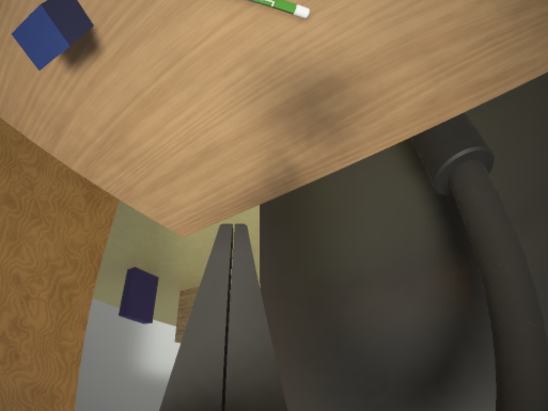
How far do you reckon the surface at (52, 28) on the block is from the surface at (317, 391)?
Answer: 0.545 metres
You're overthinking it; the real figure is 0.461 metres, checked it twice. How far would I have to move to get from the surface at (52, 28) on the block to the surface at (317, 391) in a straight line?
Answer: 0.461 metres
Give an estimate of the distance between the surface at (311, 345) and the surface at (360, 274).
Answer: 0.122 metres
